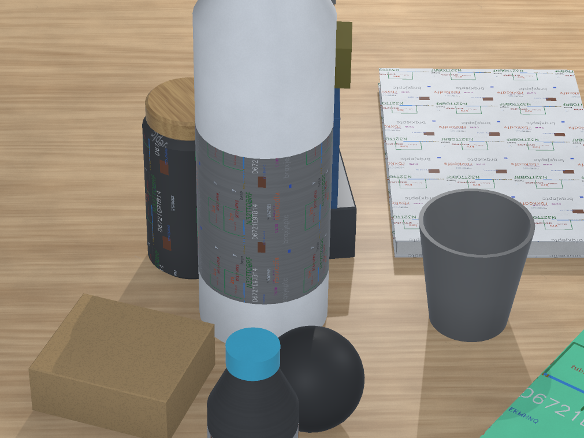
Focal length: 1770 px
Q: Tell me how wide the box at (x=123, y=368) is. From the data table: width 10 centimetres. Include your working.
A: Actual size = 10.0 cm, as given
Answer: 10.0 cm
